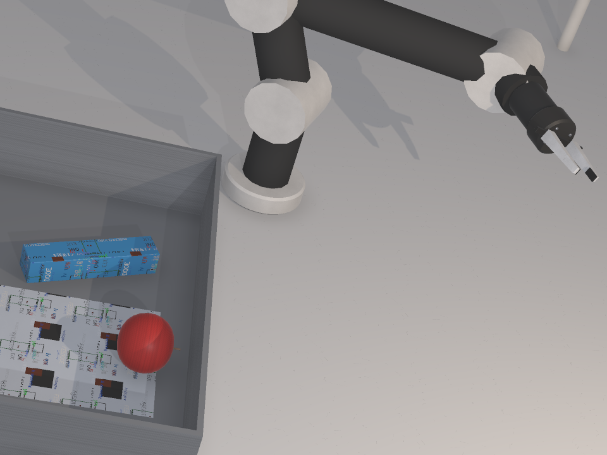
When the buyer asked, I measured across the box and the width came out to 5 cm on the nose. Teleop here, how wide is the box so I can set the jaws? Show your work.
True size = 5.0 cm (your figure)
So the width is 5.0 cm.
